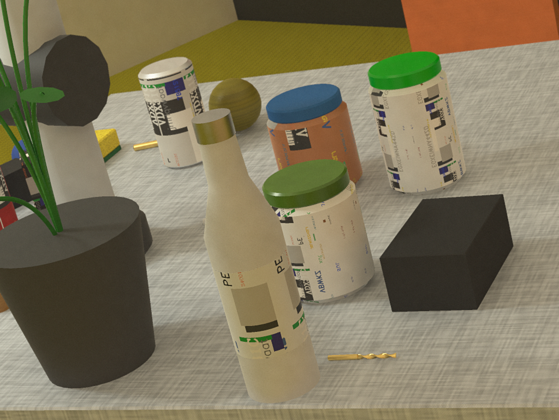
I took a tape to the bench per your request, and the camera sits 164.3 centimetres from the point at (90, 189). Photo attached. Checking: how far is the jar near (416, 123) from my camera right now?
160.3 centimetres

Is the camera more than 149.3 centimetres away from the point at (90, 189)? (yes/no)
Yes

